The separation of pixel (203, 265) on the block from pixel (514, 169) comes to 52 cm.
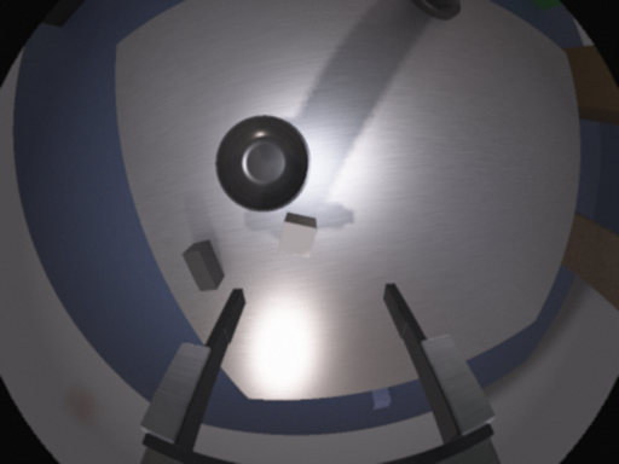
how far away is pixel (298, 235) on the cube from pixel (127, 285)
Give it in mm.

Straight line: 1988 mm.

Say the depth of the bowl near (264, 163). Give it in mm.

The depth is 239 mm.

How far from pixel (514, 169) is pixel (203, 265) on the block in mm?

520 mm

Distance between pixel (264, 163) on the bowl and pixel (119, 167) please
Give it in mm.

Straight line: 1470 mm.

